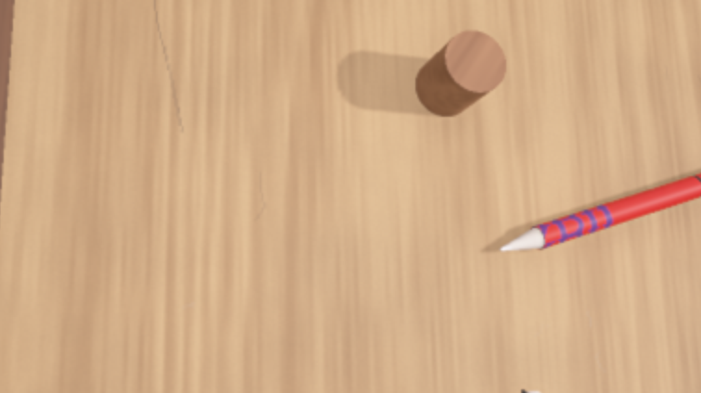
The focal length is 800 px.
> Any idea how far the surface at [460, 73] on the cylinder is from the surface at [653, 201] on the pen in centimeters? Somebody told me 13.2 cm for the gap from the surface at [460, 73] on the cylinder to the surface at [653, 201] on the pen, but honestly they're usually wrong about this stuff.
7.5
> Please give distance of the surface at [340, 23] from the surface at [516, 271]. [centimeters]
8.9
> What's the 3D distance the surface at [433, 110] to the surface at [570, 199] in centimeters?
5
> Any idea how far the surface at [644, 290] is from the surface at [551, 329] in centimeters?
3.4
